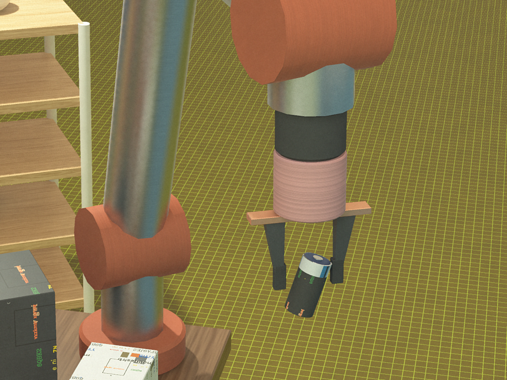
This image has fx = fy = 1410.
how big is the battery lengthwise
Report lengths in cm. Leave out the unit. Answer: 5.4
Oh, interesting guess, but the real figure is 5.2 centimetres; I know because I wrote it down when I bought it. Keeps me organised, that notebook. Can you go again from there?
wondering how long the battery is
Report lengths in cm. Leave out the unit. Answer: 5.2
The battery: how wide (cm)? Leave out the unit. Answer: 2.5
